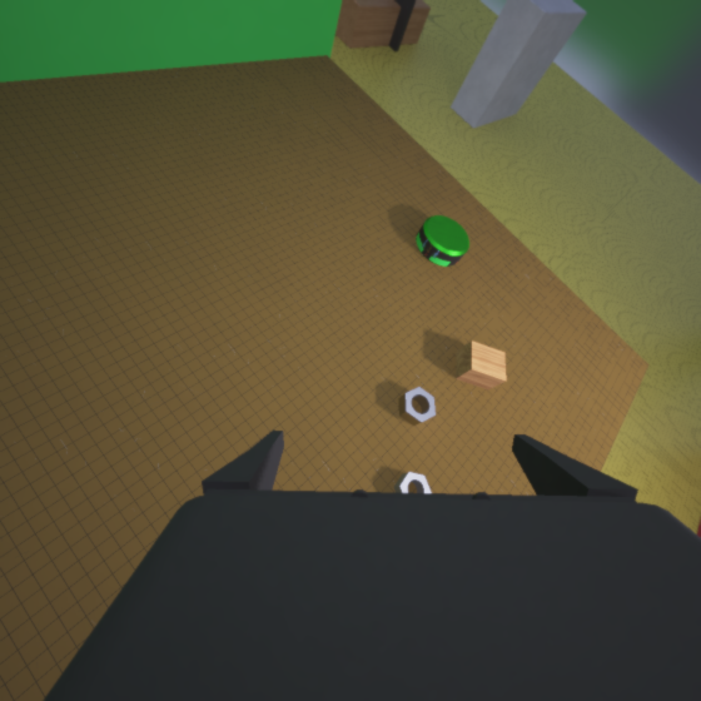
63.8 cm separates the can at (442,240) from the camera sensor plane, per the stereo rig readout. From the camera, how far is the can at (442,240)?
63.8 cm.
